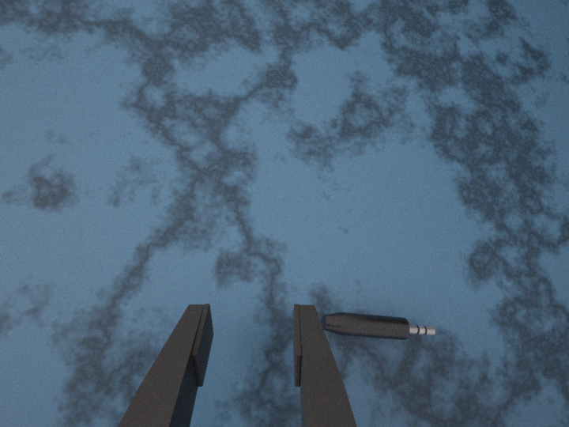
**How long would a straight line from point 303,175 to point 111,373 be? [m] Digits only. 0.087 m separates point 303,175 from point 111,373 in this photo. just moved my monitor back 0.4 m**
0.087

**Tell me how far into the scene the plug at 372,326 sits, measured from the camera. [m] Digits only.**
0.114

